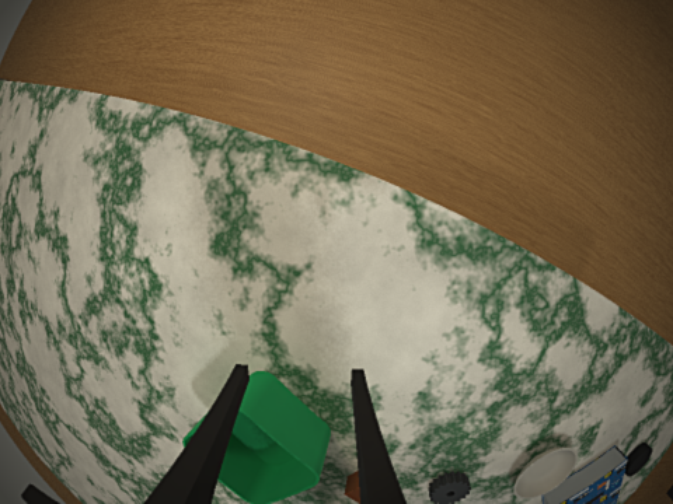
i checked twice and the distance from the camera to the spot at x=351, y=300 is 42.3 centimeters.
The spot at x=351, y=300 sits 42.3 centimeters from the camera.
